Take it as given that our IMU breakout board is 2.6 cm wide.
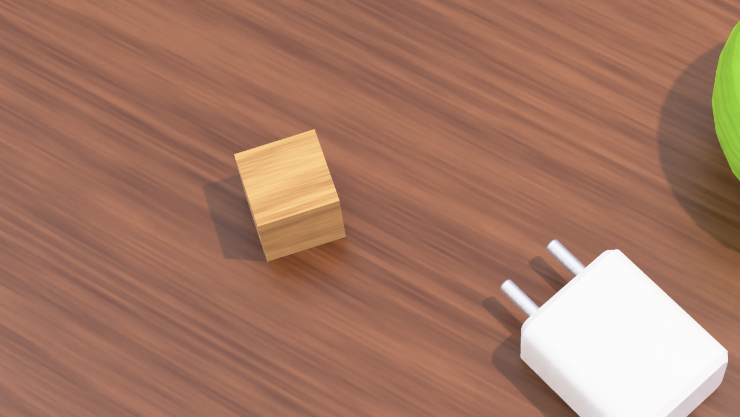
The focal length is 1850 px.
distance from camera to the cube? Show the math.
True size ≈ 2.6 cm
Opposite edges: (250, 208), (332, 182)
Size in the image = √((332 − 250)² + (208 − 182)²) = 86 px
Depth = focal length × true size / size in the image = 1850 × 2.6 / 86 = 55.9 cm
